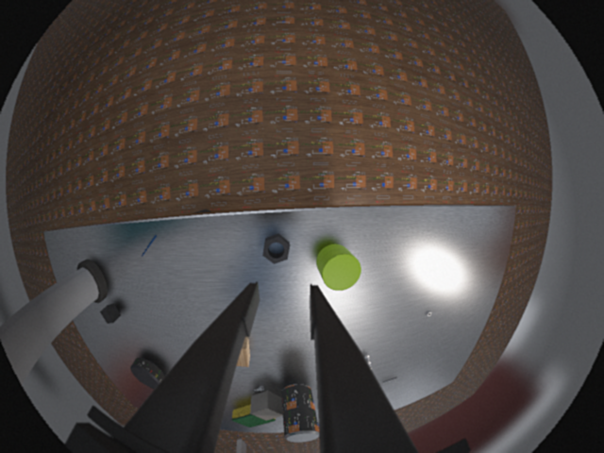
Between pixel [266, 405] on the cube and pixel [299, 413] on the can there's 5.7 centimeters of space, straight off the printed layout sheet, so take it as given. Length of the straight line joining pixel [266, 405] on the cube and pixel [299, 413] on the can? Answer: 5.7 centimeters
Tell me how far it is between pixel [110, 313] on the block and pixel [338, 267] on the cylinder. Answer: around 30.8 centimeters
